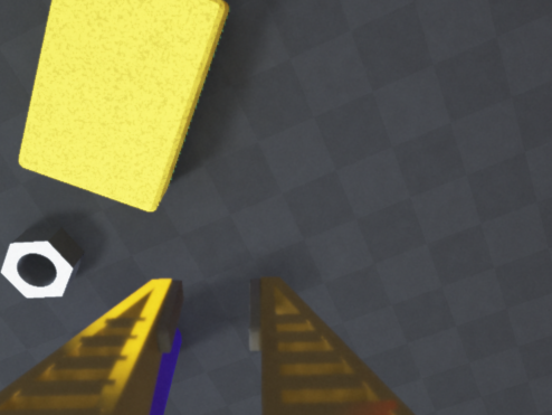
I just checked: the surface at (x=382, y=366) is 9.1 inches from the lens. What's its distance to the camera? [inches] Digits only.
9.1

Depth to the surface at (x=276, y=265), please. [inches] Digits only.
8.1

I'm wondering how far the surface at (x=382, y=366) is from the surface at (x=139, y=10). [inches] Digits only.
7.9

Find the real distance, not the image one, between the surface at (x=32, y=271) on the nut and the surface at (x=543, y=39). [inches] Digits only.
9.2

